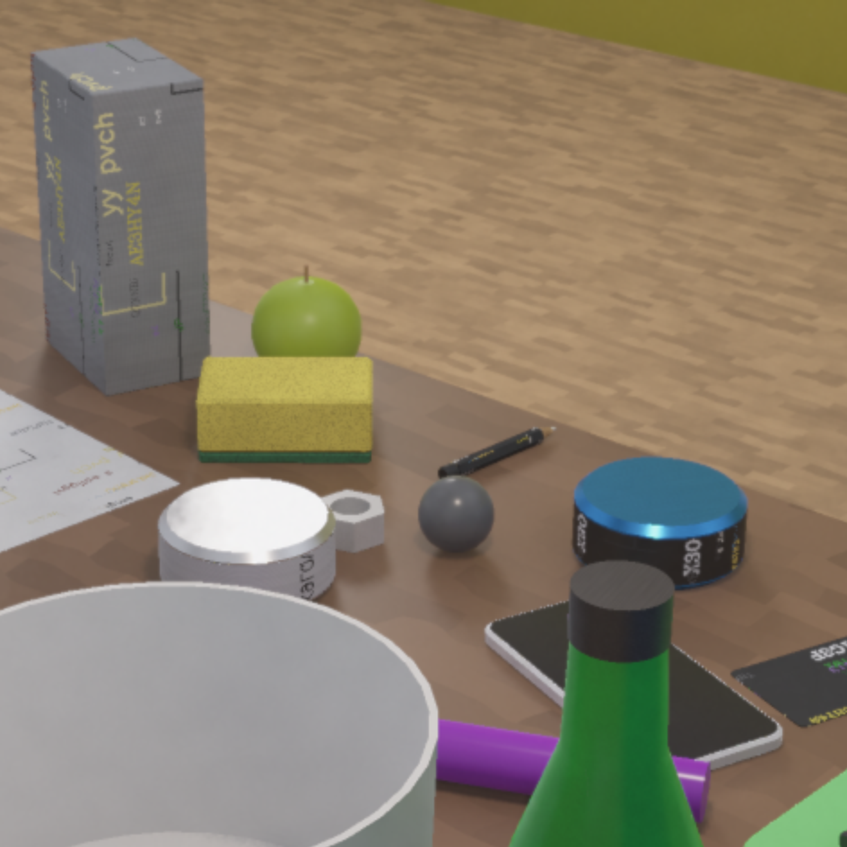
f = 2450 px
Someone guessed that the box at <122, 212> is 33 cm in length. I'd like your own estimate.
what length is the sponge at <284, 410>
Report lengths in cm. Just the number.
9.1
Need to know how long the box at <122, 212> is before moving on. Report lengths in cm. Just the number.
19.8
